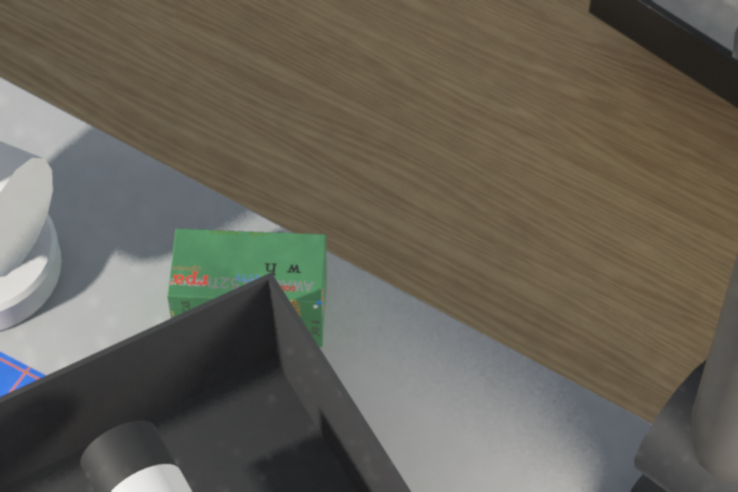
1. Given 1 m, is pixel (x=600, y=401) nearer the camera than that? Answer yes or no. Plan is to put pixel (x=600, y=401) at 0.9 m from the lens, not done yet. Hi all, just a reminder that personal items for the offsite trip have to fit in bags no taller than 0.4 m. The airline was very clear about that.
no
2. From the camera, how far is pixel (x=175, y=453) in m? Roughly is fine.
1.4
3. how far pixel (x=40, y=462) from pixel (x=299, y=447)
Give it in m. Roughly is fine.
0.2
